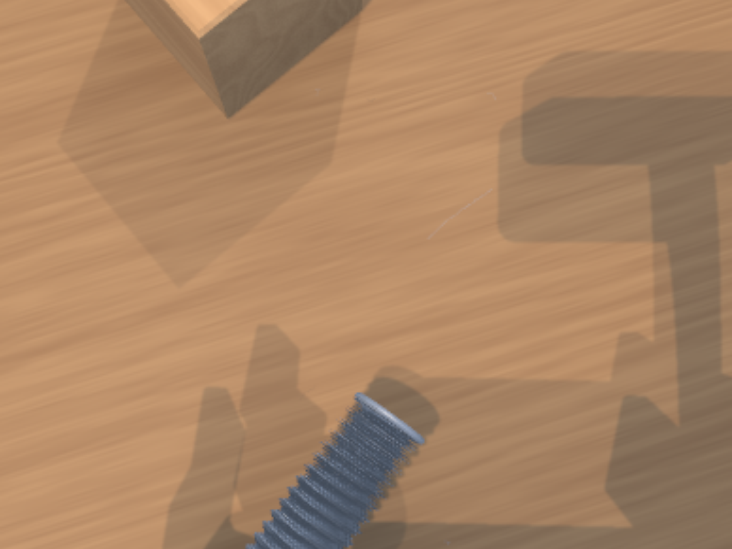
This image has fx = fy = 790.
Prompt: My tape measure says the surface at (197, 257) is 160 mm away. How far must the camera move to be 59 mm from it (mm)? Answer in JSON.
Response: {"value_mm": 101}

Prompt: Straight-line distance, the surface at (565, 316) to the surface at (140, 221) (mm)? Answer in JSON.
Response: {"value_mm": 88}

